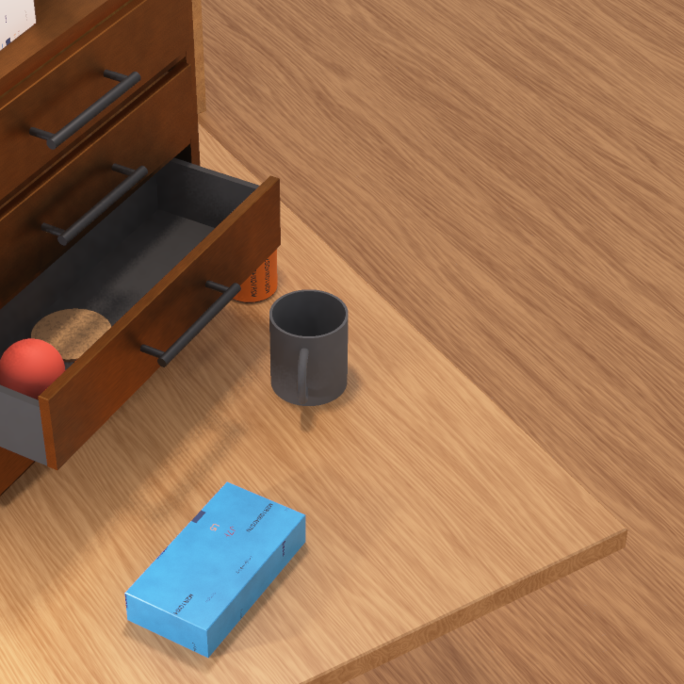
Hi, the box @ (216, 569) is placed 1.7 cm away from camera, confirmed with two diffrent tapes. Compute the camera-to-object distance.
That 1.7 cm doesn't fit this picture. I'd estimate 1.7 meters.
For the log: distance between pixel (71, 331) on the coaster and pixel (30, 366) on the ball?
0.14 meters
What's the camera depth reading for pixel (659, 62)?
3.87 meters
